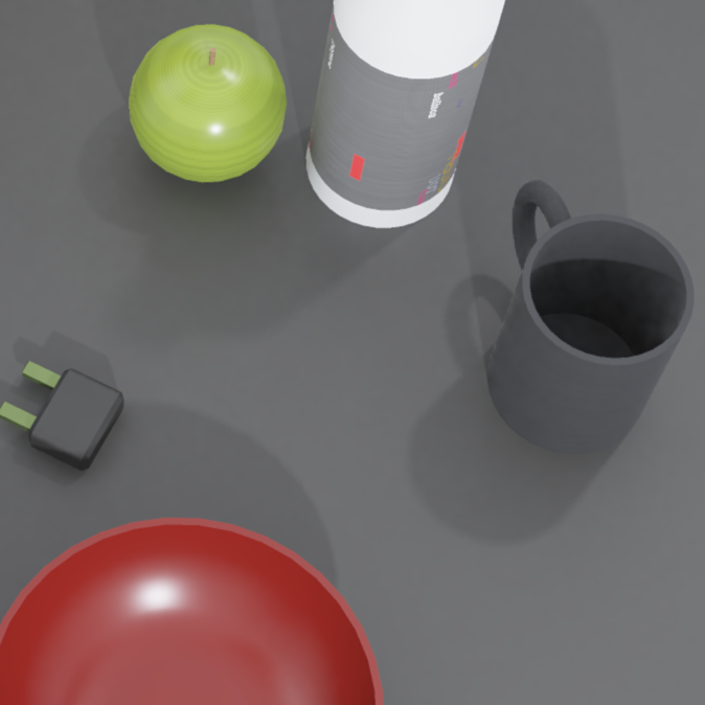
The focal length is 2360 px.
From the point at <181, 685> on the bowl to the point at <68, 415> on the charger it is 125 millimetres.
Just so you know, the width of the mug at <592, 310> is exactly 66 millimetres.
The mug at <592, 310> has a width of 66 millimetres.
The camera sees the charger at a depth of 997 millimetres.
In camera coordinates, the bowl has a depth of 958 millimetres.
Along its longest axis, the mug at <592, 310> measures 105 millimetres.
